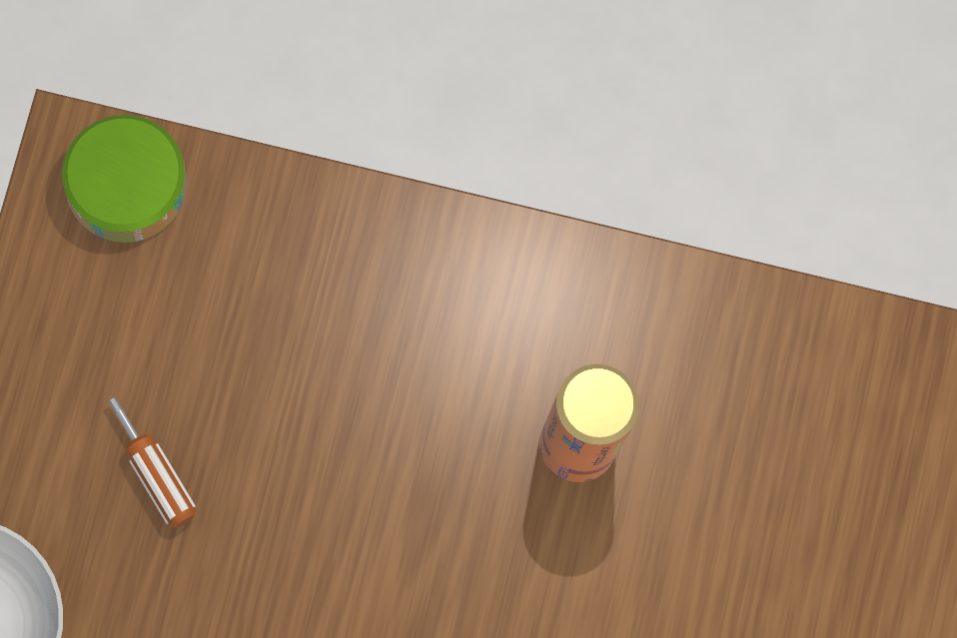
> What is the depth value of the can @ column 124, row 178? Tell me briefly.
I'd say 177 cm.
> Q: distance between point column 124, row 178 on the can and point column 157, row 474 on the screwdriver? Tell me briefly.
Just about 21 cm.
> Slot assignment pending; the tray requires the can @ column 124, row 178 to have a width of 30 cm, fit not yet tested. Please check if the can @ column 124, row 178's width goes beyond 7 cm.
Yep
